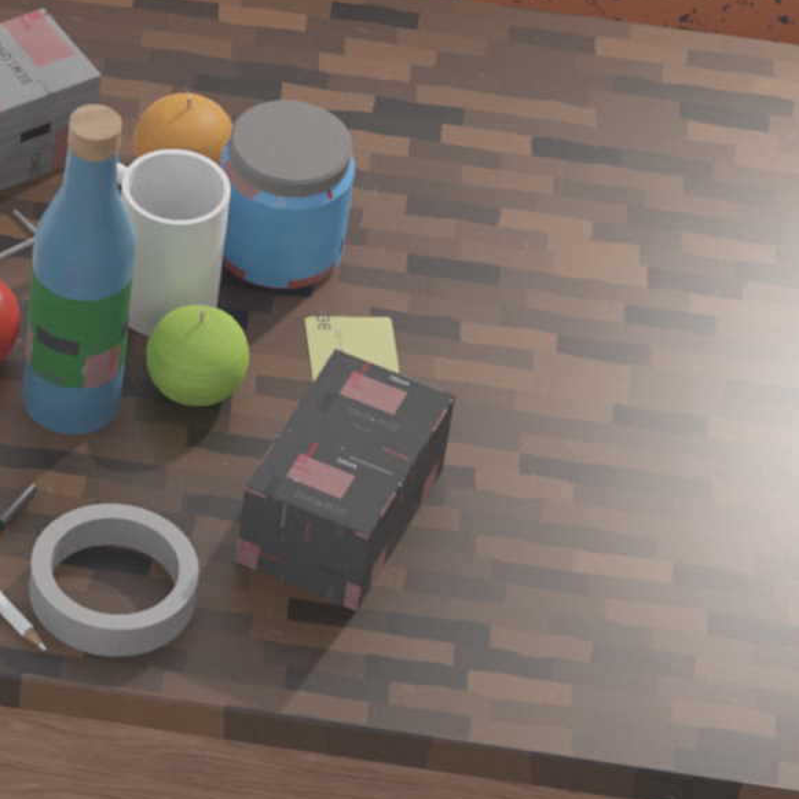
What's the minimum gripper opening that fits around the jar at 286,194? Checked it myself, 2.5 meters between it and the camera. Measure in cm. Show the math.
Distance = 250.0 cm (given)
Endpoints: (230, 194), (349, 194)
Apparent size = 349 - 230 = 119 px
Focal length ≈ 4570 px
Physical size = distance · apparent size / focal length = 250.0 · 119 / 4570 = 6.5 cm
